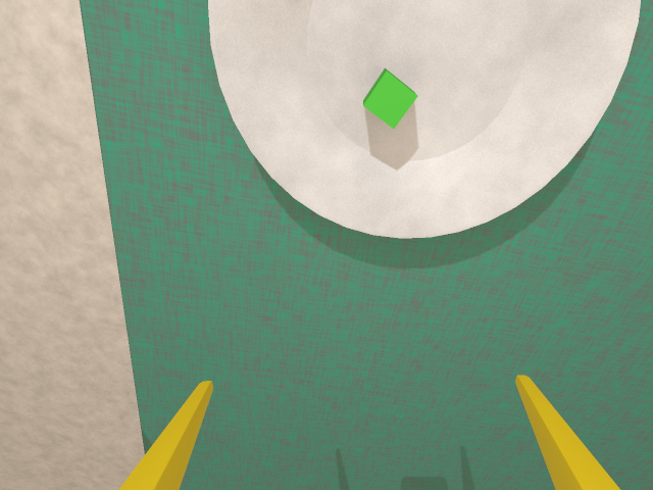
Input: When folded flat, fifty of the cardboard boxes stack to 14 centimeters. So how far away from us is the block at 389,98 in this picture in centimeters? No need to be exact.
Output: 19 centimeters or so.
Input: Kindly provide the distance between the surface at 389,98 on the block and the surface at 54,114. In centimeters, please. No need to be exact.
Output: Just about 130 centimeters.
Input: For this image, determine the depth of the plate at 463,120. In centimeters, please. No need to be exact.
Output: Close to 21 centimeters.
